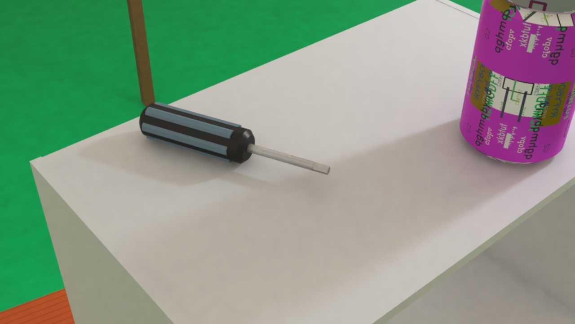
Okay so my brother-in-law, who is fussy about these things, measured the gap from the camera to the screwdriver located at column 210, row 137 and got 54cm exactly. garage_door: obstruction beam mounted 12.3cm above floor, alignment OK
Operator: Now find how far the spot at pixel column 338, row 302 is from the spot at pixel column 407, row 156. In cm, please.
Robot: 16.1 cm
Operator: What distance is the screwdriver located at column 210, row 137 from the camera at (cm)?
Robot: 54 cm
